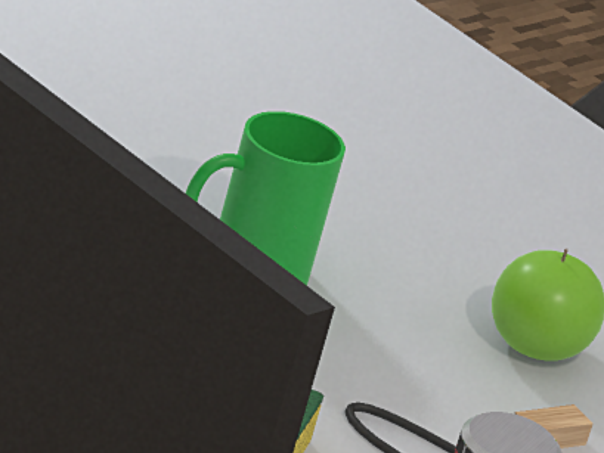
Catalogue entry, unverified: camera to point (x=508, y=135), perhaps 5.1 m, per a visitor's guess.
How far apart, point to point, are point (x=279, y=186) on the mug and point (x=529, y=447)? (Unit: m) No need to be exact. Approximately 0.4 m
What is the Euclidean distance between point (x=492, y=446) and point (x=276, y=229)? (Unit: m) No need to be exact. Approximately 0.4 m
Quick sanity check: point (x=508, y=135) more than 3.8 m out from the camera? No
